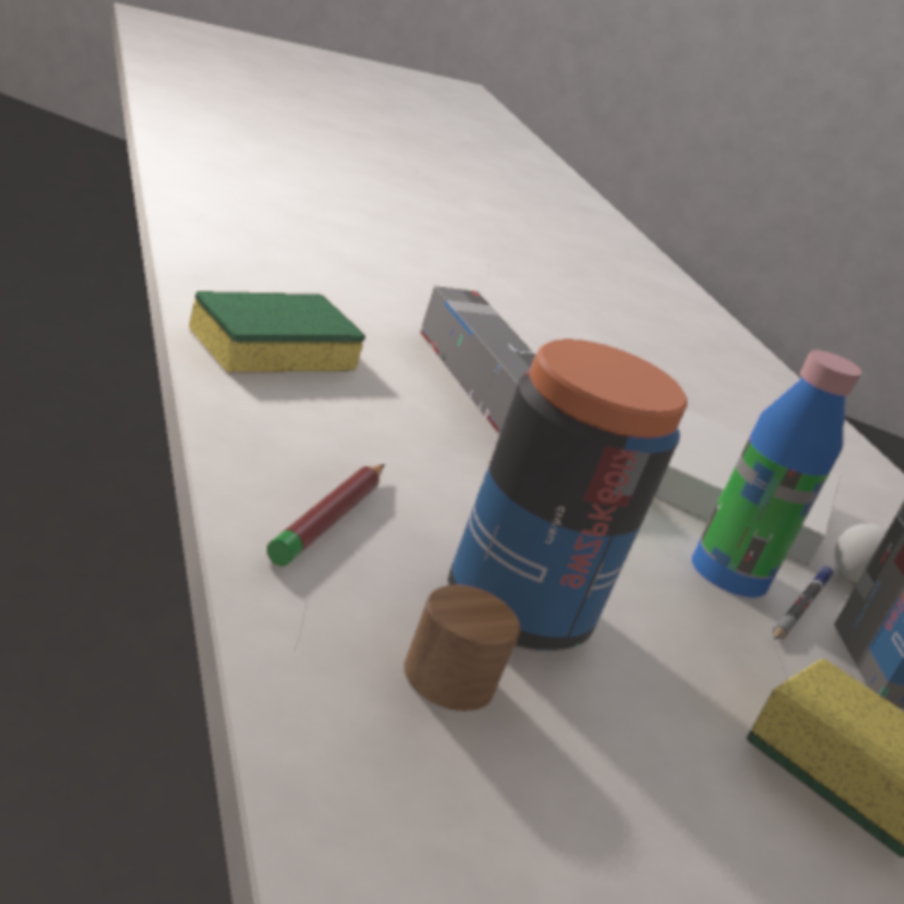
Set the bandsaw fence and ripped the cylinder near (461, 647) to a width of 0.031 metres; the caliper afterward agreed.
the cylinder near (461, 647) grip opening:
0.031 metres
